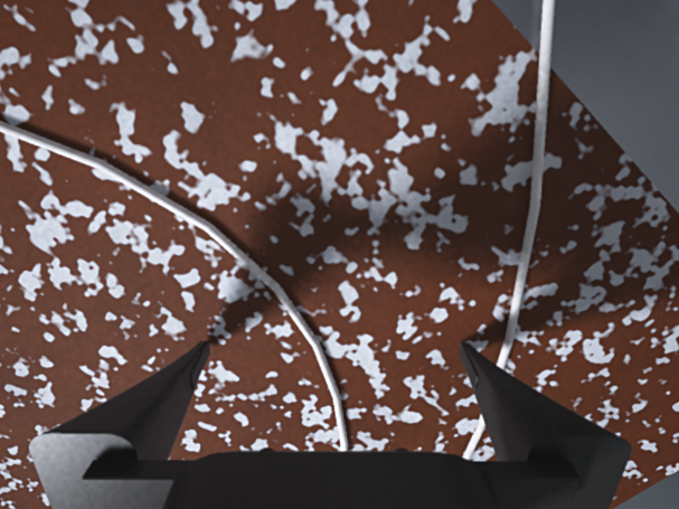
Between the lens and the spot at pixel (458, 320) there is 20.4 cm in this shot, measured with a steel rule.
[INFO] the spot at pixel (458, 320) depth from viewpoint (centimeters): 20.4
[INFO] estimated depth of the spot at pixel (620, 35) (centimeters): 15.2
